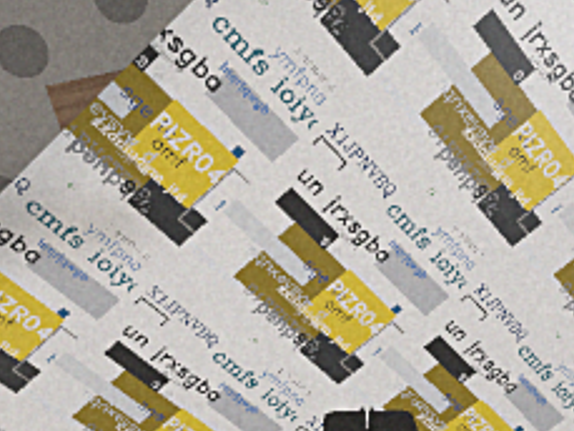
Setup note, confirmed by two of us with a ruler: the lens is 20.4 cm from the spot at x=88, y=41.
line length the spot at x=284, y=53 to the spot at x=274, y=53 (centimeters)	0.3
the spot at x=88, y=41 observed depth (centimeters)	20.4
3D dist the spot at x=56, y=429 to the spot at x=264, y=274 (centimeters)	9.9
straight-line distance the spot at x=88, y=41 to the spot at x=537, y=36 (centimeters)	13.5
